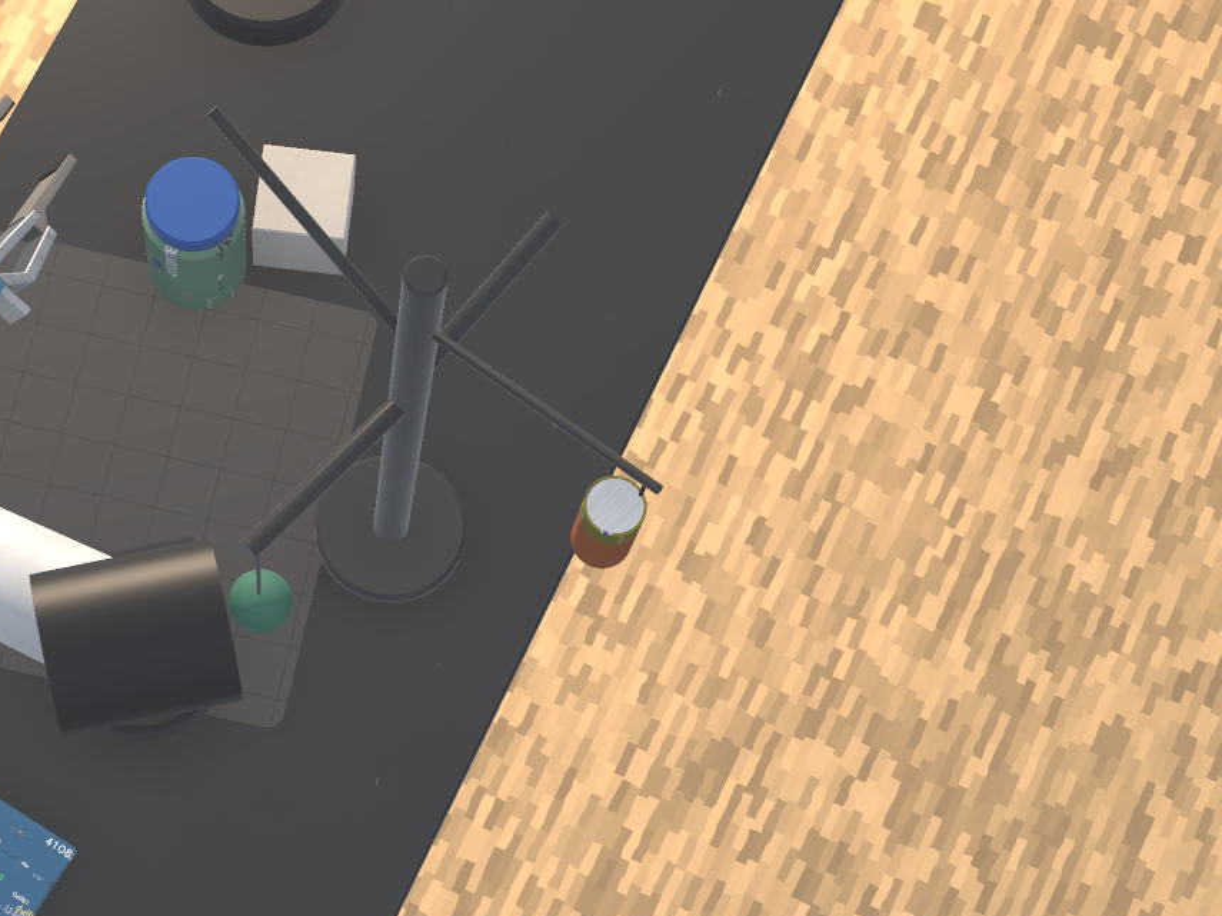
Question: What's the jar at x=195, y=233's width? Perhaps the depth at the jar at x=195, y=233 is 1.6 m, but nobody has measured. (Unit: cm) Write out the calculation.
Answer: Depth: about 173.5 cm
Endpoints: (145, 233), (245, 233)
Apparent span = 245 - 145 = 100 px
Focal length: about 2600 px
Physical span = depth * apparent span / focal length = 173.5 * 100 / 2600 = 6.7 cm
